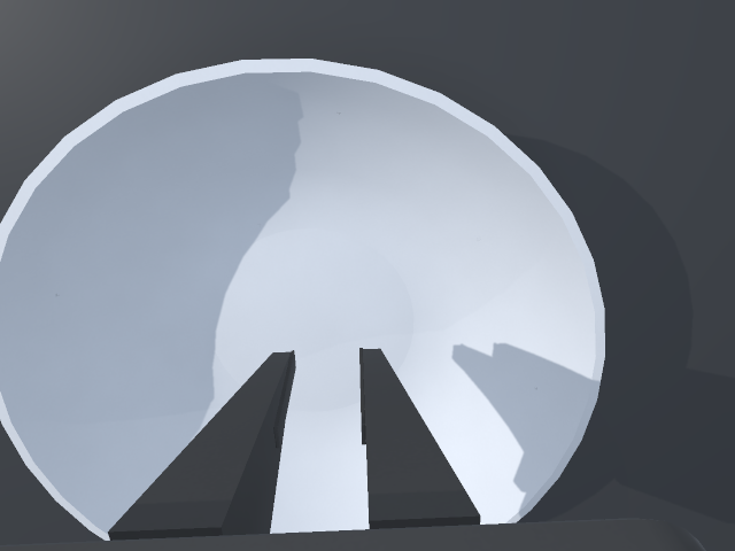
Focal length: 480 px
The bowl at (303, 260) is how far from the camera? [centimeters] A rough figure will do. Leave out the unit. 18
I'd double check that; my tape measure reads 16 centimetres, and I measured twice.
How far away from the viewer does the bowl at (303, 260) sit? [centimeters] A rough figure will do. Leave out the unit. 16
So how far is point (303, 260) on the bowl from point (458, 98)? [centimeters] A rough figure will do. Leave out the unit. 7
